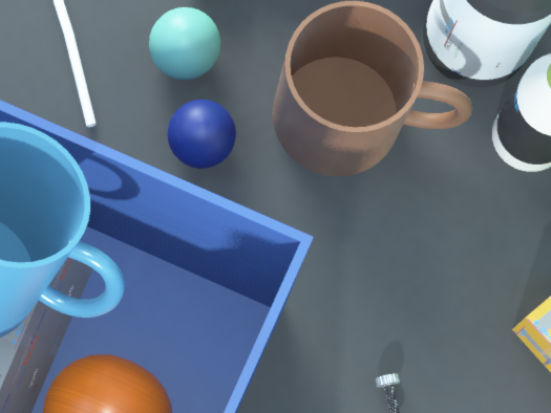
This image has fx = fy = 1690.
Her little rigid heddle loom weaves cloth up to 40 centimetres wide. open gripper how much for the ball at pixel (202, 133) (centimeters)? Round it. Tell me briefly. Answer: I'd estimate 4 centimetres.
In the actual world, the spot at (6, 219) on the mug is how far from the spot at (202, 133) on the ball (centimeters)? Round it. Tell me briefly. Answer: 15 centimetres
